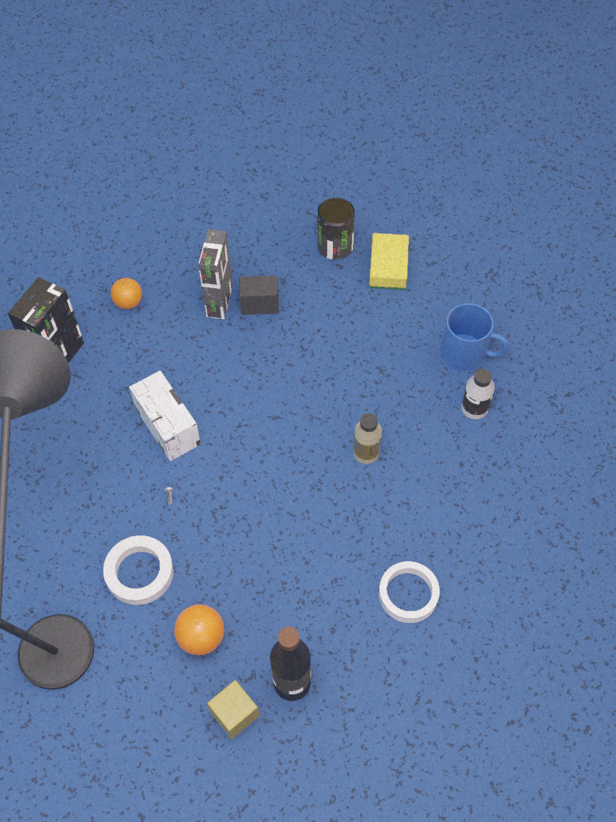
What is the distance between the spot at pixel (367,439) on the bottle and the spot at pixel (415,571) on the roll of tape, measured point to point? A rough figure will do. About 24 cm.
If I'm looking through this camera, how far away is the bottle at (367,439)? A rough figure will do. About 175 cm.
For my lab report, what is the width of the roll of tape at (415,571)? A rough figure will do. About 10 cm.
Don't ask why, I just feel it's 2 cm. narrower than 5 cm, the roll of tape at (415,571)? No.
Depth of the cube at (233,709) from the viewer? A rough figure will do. About 155 cm.
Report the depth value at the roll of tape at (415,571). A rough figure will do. About 170 cm.
